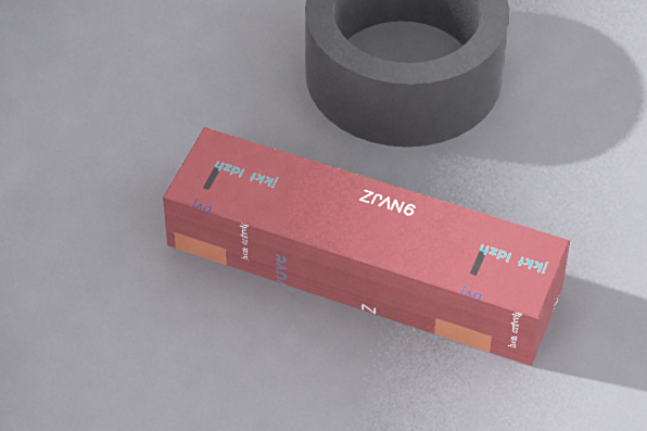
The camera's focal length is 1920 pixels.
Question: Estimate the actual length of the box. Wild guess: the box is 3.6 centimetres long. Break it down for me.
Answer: Distance from the camera ~ 90.8 cm
Endpoints: (173, 178), (555, 304)
Apparent span = sqrt((555 - 173)**2 + (304 - 178)**2) = 402 px
Real span = distance from the camera * apparent span / focal length = 90.8 * 402 / 1920 = 19.0 cm
